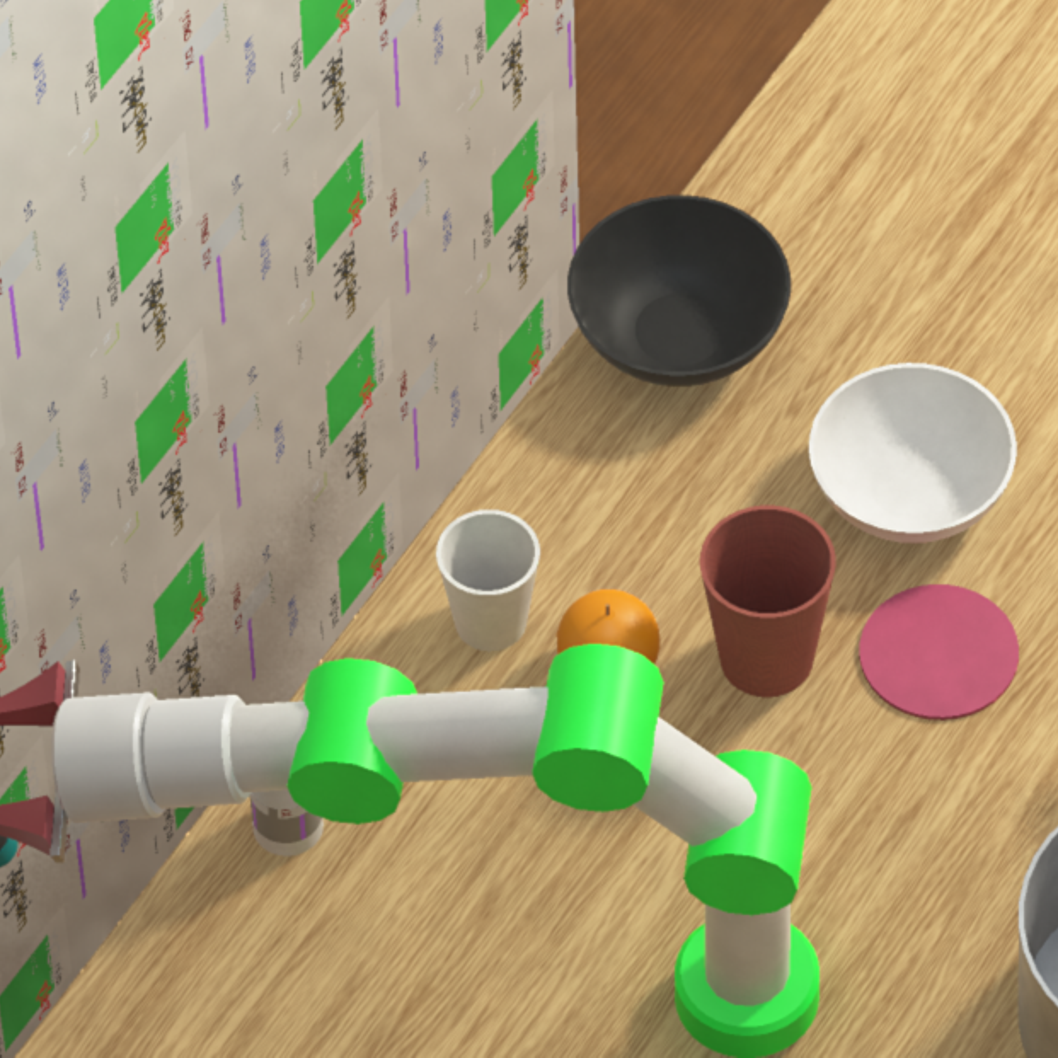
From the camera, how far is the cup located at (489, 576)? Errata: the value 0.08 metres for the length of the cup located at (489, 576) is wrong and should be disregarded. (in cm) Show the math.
True size ≈ 9.1 cm
Edges: (488, 510), (488, 649)
Size in pixels = 649 − 510 = 139 px
Focal length ≈ 8010 px
Distance = focal length × true size ÷ size in pixels = 8010 × 9.1 ÷ 139 = 524.4 cm
